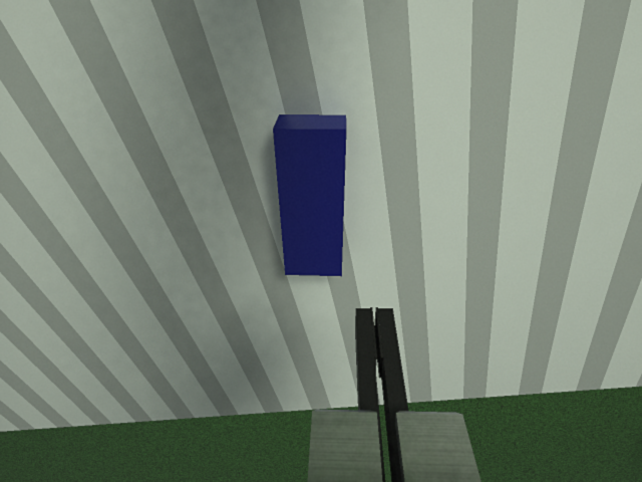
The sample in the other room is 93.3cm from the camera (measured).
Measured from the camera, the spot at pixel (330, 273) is 26.5cm away.
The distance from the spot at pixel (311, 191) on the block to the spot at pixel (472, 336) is 21.2cm.
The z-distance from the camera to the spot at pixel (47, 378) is 40.3cm.
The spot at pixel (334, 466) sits 7.5cm from the camera.
